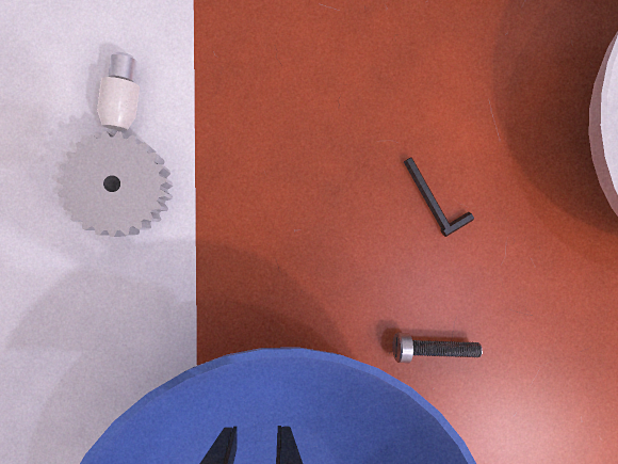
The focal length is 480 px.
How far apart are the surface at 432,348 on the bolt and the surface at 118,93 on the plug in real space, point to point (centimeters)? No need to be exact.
I get 20 cm.
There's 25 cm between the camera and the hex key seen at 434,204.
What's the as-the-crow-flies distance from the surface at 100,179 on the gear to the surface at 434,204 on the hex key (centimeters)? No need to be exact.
It comes to 16 cm.
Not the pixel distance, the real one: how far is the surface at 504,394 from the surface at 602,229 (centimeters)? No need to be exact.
Straight line: 10 cm.
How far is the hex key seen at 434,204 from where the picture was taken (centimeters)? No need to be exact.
Based on your figure, 25 cm.
